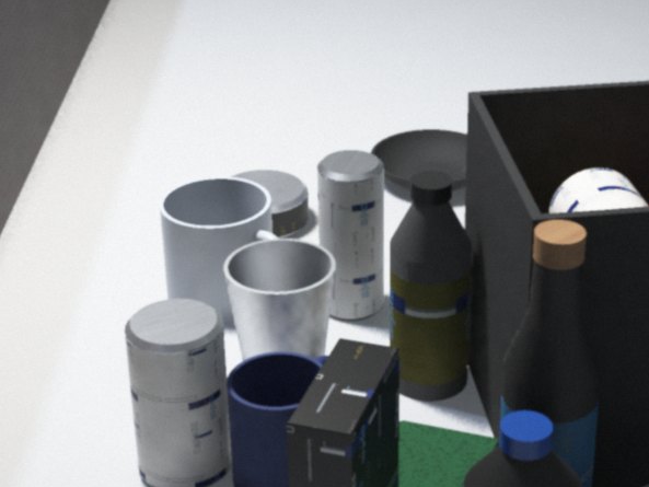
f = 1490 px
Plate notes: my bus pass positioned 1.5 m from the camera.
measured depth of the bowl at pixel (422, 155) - 1.48 m
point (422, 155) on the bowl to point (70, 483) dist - 0.57 m
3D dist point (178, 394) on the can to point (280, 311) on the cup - 0.12 m
